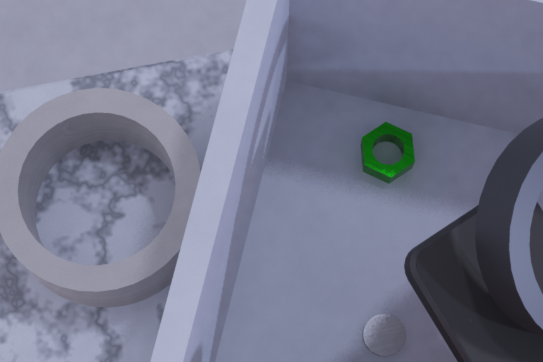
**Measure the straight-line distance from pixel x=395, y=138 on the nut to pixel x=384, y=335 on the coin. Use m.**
0.1 m.

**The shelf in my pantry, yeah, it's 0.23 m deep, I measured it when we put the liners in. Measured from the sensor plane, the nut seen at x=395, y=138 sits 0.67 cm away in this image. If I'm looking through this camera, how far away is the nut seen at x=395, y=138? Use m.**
It looks closer to 0.67 m, so I'd double-check that 0.67 cm.

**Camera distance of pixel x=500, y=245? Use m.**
0.49 m.

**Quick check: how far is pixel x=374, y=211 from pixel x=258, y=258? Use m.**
0.06 m.

